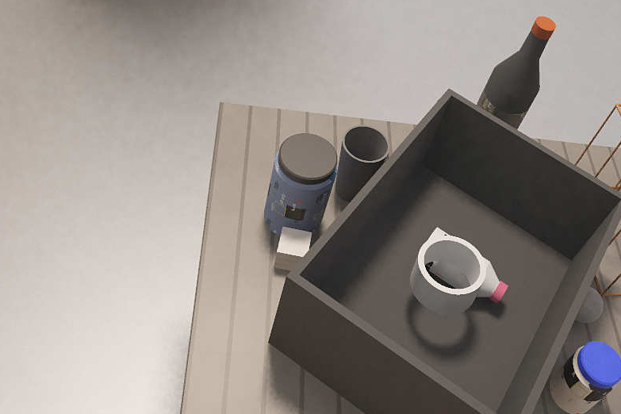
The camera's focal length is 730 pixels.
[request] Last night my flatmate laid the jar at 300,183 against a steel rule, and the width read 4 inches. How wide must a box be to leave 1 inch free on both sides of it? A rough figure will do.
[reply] 6 inches.
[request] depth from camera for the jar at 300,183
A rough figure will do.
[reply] 47 inches.
